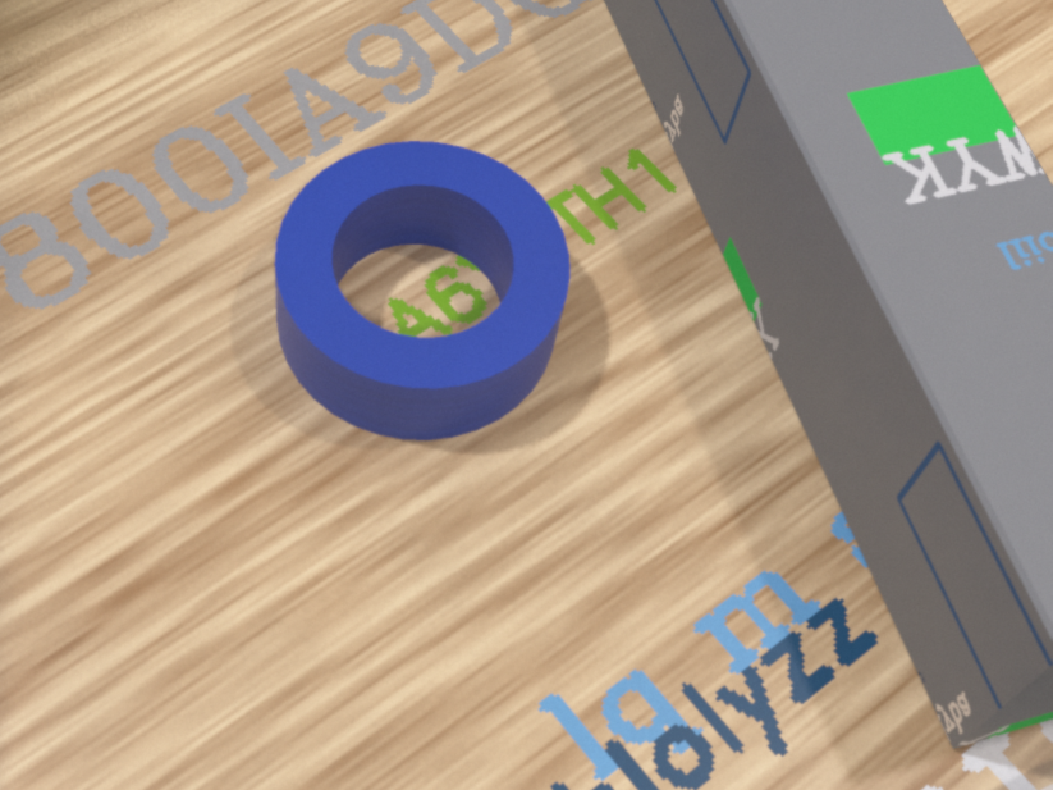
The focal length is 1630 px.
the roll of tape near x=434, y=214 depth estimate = 30.1 cm
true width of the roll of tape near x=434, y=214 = 5.1 cm
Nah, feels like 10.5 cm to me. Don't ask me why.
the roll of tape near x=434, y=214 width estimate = 5.1 cm
